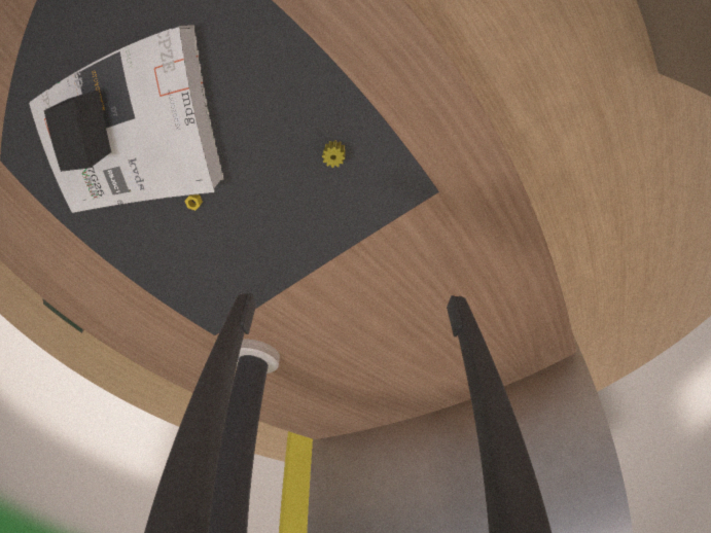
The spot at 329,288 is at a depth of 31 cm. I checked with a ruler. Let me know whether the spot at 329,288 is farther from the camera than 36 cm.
No
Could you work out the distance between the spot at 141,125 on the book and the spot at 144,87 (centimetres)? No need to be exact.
3 cm
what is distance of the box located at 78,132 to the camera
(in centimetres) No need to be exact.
The camera is 13 cm from the box located at 78,132.
